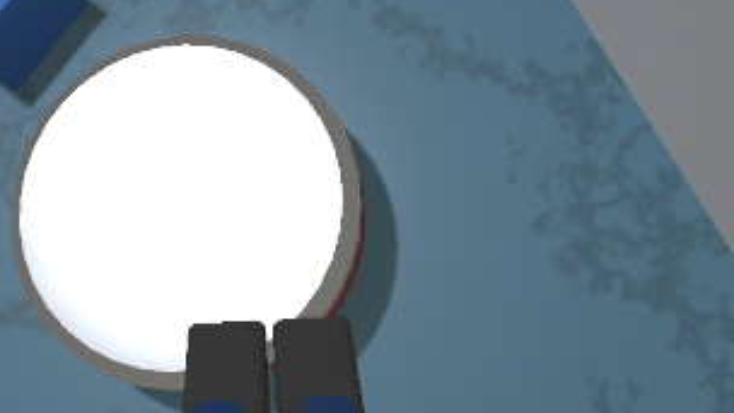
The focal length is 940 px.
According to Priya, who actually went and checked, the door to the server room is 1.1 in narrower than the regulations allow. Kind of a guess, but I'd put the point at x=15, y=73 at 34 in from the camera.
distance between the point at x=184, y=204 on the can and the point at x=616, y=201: 4.3 in
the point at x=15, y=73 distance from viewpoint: 10 in
